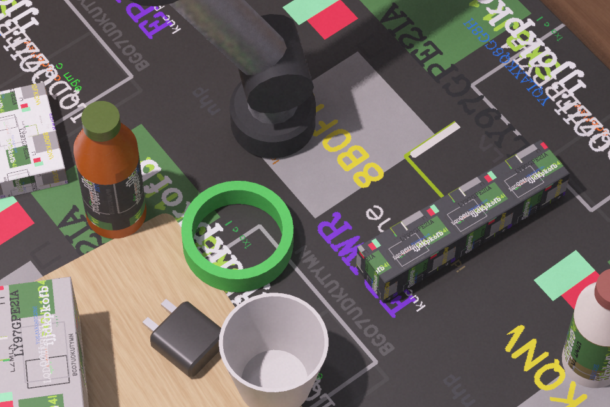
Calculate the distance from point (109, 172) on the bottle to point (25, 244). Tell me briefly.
14 centimetres or so.
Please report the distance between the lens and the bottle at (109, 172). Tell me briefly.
155 centimetres or so.
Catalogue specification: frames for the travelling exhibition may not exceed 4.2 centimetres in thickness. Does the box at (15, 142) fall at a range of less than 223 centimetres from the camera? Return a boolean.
True
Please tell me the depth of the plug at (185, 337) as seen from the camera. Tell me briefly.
Approximately 158 centimetres.
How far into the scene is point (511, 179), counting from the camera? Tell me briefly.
Somewhere near 163 centimetres.
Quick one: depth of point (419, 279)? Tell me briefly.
Around 163 centimetres.
